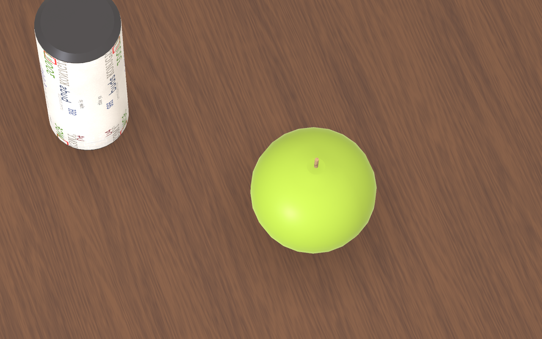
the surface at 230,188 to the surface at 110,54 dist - 0.5 feet
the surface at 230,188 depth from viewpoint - 4.5 feet
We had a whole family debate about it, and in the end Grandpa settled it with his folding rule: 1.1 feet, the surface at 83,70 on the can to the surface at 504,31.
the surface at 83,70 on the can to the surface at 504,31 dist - 1.1 feet
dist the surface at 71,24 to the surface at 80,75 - 0.1 feet
